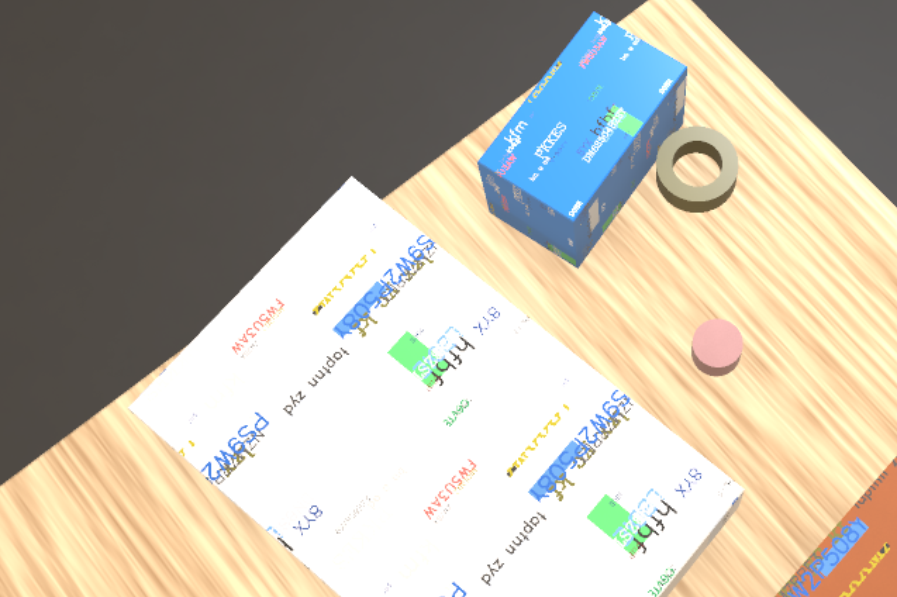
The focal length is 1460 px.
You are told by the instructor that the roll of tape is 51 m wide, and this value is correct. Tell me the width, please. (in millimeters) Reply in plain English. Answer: About 51 millimetres, going by the photo. Is 51 m a typo?
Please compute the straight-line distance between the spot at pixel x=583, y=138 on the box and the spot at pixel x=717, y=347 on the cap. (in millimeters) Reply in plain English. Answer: It comes to 150 millimetres.
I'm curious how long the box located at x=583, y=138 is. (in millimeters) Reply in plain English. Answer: It's 139 millimetres long.
